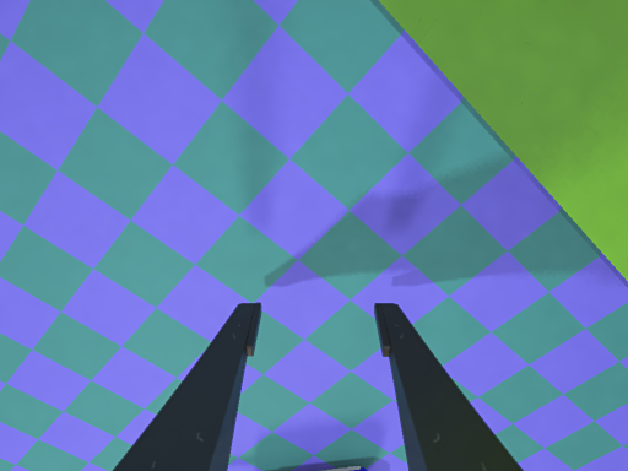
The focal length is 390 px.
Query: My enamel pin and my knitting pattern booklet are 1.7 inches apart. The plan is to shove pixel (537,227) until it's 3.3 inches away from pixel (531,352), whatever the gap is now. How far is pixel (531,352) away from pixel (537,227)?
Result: 2.6 inches
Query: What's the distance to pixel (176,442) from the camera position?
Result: 3.7 inches
